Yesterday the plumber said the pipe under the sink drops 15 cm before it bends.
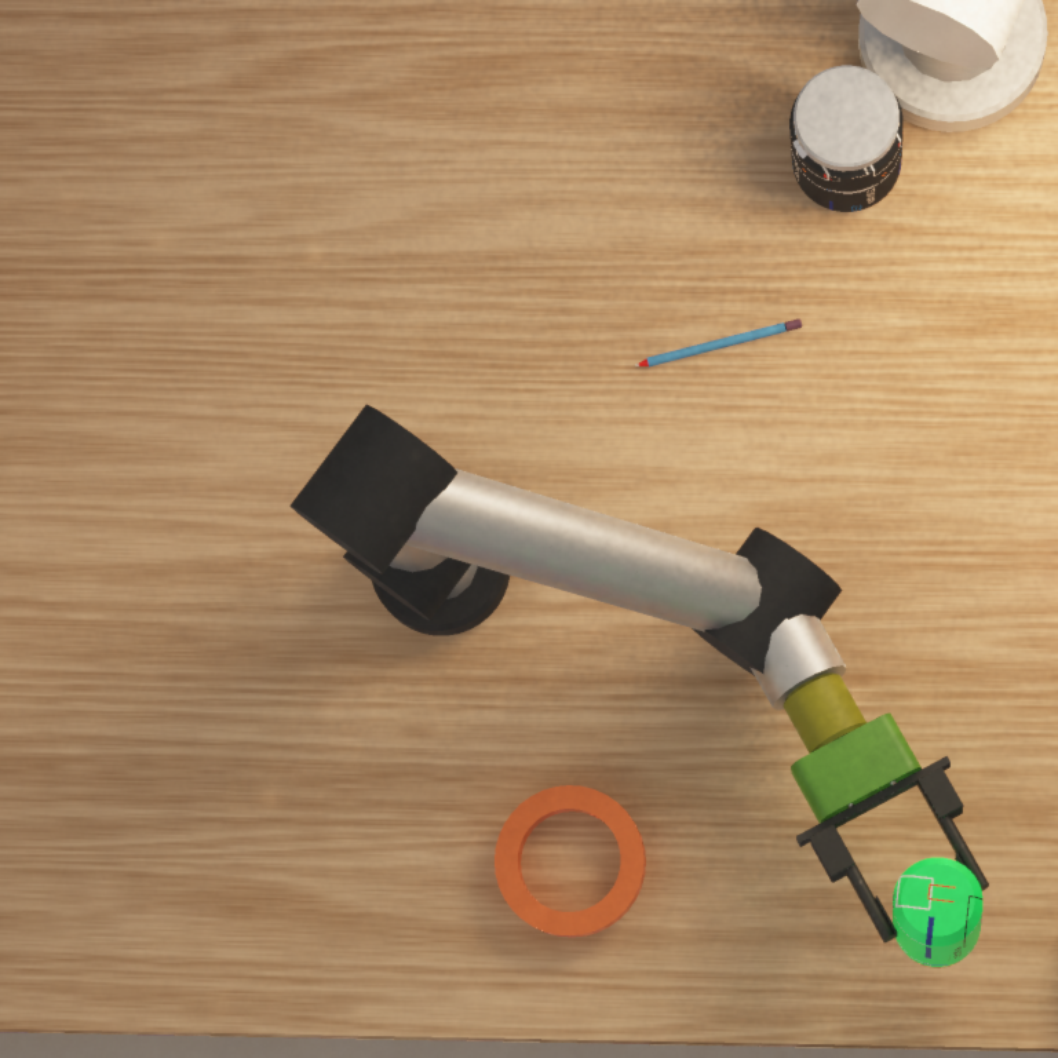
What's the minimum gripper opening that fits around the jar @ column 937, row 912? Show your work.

Depth ≈ 230.7 cm
Edges: (893, 912), (981, 912)
Size in the image = 981 - 893 = 88 px
Focal length ≈ 3360 px
Real size = depth × size in the image / focal length = 230.7 × 88 / 3360 = 6.0 cm
